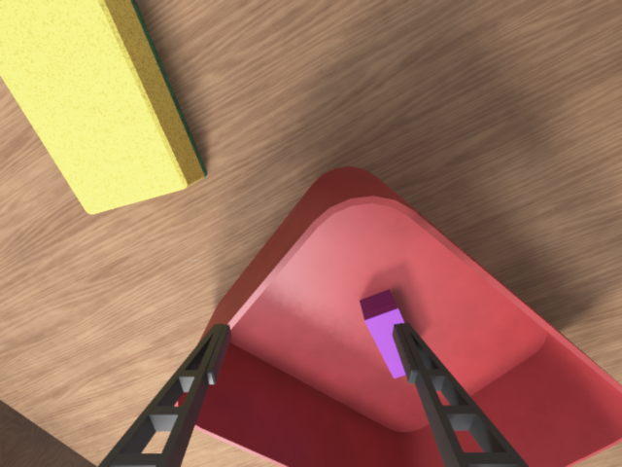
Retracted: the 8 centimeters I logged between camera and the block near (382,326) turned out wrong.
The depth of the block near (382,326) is 22 centimeters.
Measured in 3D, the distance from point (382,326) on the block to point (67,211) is 26 centimeters.
